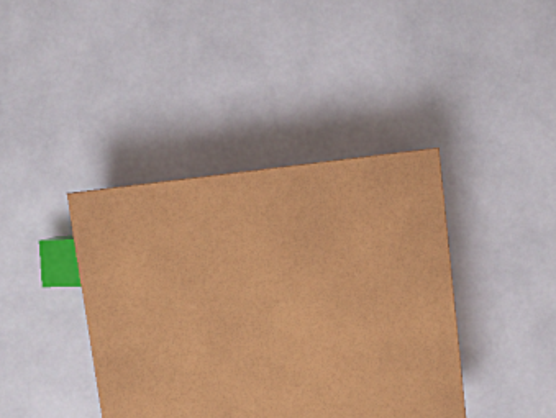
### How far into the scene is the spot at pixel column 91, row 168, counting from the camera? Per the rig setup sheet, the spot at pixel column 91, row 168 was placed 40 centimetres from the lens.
40 centimetres.

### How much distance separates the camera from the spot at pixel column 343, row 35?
38.7 centimetres.

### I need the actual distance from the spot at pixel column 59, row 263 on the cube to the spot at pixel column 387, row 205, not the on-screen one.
19.1 centimetres.

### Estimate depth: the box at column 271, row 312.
33.4 centimetres.

